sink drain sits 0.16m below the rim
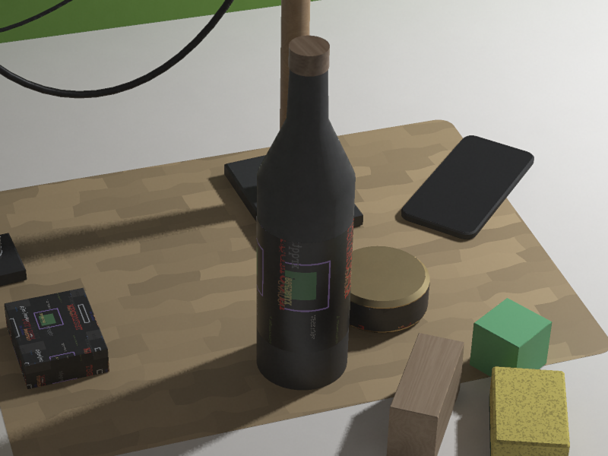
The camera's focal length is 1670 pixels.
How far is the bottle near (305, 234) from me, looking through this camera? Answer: 1.27m.
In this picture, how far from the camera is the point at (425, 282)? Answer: 1.43m.
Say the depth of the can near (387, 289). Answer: 1.42m.
